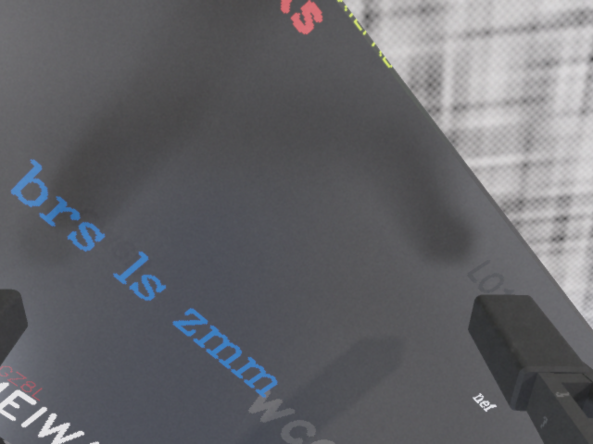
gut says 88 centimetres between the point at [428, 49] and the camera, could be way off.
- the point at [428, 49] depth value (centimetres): 12.6
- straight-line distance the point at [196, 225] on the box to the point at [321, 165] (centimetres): 2.4
